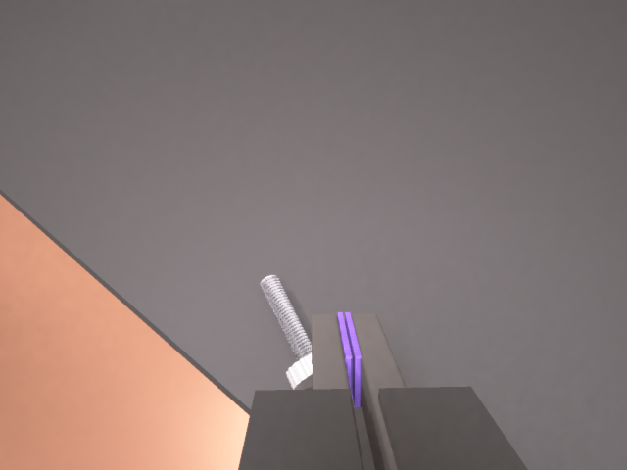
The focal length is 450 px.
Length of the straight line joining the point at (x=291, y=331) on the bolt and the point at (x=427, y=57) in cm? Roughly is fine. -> 17 cm
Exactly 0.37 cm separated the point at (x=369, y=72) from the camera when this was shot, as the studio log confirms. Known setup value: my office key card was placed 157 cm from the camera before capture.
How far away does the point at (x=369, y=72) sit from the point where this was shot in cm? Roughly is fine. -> That 0.37 cm doesn't fit this picture. I'd estimate 25 cm.
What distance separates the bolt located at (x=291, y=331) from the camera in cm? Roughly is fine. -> 17 cm
